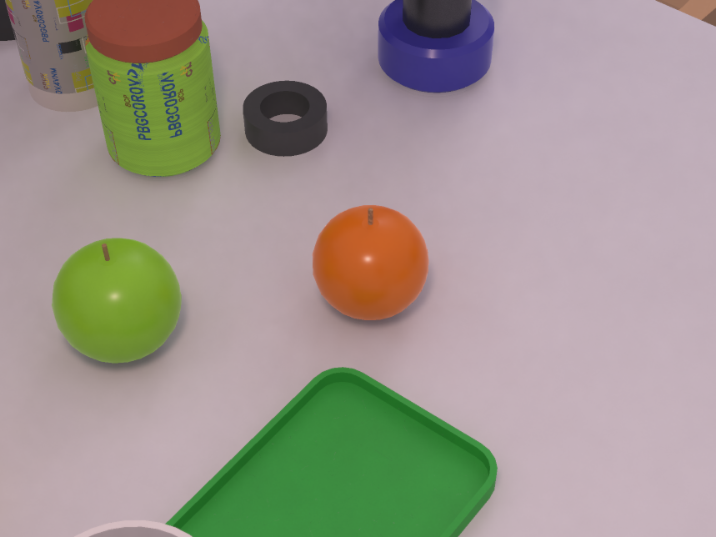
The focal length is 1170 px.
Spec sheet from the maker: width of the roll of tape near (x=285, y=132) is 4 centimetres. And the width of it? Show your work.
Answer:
Actual span ≈ 4.0 cm (given)
No estimate is needed, so the answer is 4.0 cm.
